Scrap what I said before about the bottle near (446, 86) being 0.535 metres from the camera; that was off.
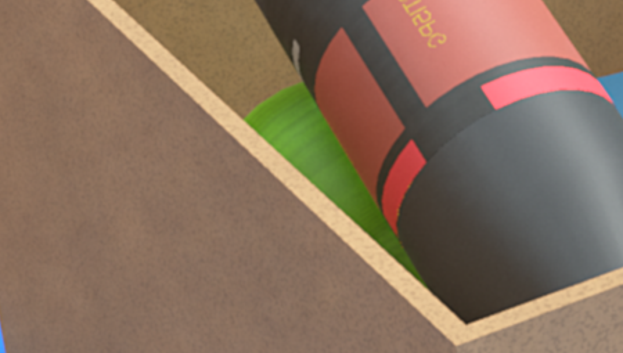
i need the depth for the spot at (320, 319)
Around 0.478 metres
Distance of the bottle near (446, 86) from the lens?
Around 0.569 metres
